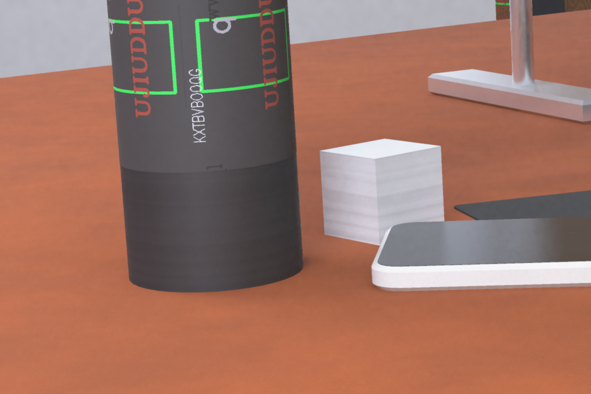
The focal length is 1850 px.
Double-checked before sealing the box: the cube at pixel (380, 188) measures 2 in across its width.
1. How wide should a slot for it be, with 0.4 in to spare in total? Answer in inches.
2.4 in.
